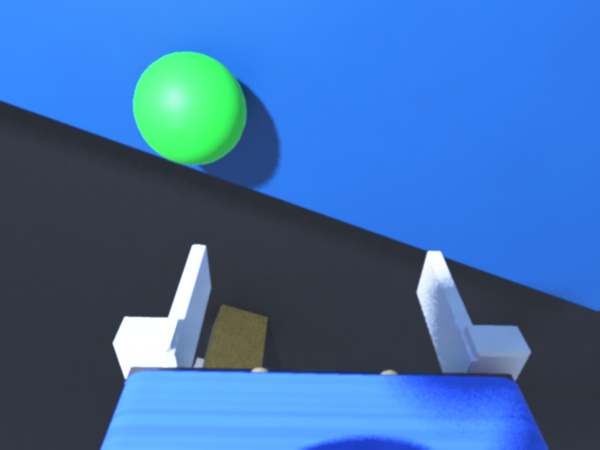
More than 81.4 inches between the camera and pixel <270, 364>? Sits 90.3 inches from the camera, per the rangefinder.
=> Yes
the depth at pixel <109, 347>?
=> The camera is 88.6 inches from pixel <109, 347>.
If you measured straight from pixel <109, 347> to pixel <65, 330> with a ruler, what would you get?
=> I get 9.3 inches.
